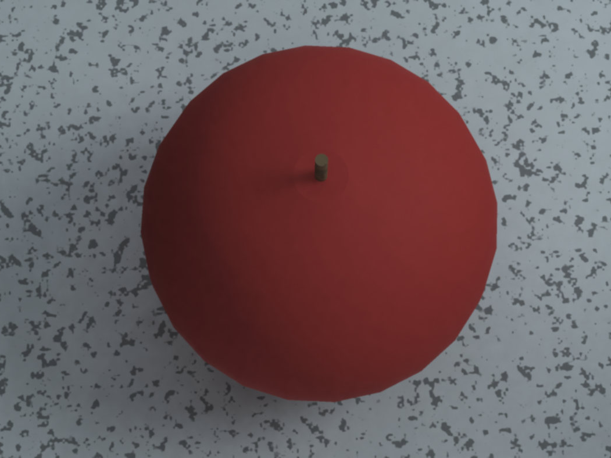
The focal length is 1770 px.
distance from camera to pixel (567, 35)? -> 43 centimeters
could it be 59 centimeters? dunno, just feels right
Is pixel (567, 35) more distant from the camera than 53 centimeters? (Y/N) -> N
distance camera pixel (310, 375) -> 36 centimeters
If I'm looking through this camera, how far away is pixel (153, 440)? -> 41 centimeters
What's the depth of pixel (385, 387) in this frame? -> 38 centimeters
